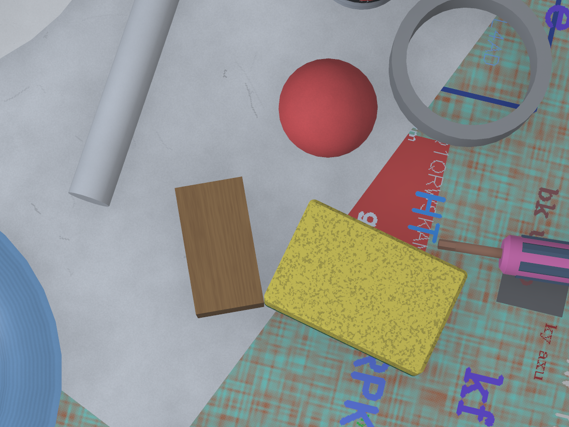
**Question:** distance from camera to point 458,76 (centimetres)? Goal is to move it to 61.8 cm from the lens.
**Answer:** 96.6

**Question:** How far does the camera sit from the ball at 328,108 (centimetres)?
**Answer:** 90.5

